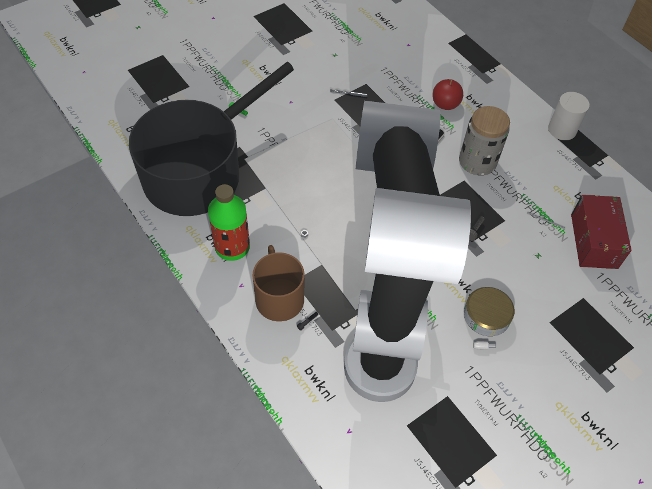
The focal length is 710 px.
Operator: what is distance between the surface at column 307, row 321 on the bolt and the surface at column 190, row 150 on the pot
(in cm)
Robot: 46.2cm
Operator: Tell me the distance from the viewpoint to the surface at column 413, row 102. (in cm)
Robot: 156.2cm
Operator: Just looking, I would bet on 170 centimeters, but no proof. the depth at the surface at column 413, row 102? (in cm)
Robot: 156.2cm
